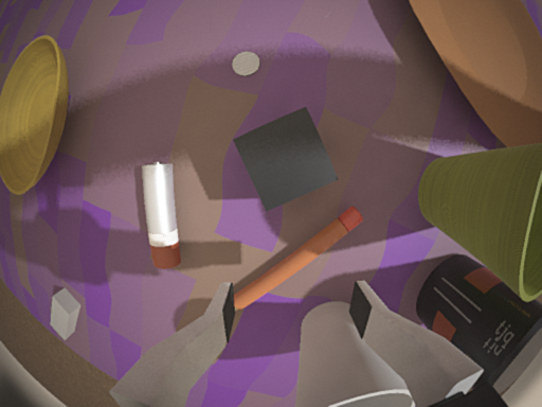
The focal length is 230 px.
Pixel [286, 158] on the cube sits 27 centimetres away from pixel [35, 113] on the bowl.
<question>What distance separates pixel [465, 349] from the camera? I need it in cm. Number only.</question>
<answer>8.6</answer>
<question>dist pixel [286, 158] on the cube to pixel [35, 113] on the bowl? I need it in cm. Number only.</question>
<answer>27</answer>
